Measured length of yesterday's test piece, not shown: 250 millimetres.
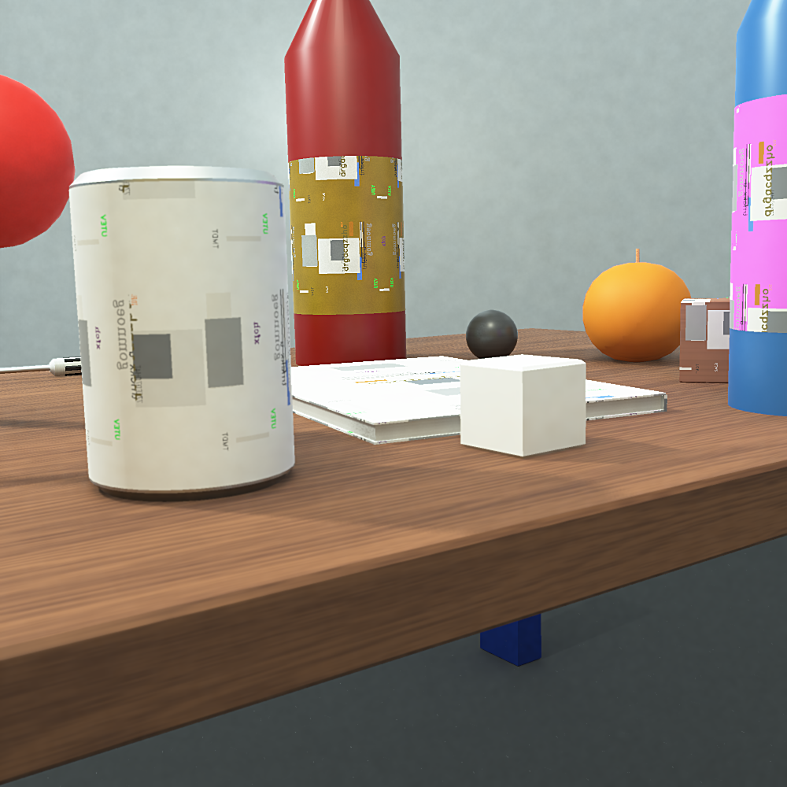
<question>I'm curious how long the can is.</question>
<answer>About 109 millimetres</answer>
